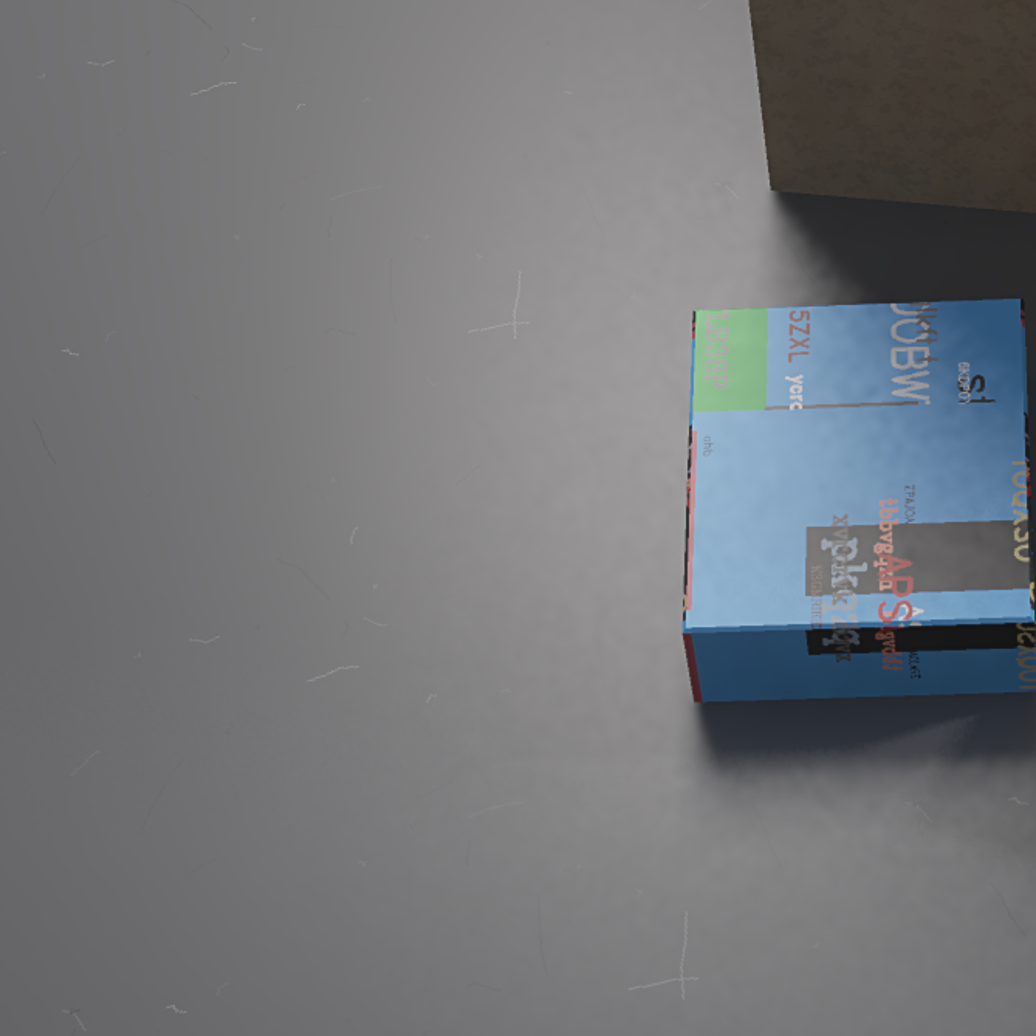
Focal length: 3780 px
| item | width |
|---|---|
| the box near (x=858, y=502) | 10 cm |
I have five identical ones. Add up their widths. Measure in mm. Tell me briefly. It works out to 500 millimeters.
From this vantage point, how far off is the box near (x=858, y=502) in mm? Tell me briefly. That's 1097 millimeters.
